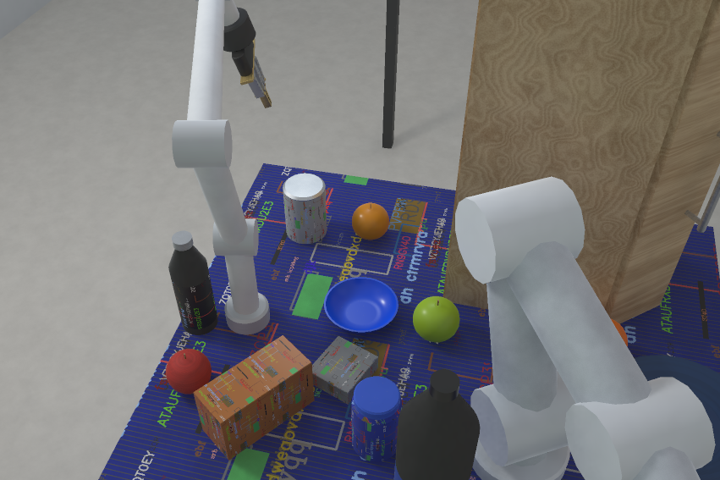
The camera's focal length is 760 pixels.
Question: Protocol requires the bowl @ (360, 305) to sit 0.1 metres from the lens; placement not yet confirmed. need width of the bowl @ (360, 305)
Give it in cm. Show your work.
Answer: Depth ≈ 124.1 cm
Edge pixels: (324, 305), (398, 305)
Size in the image = 398 − 324 = 74 px
Real size = depth × size in the image ÷ focal length = 124.1 × 74 ÷ 760 = 12.1 cm
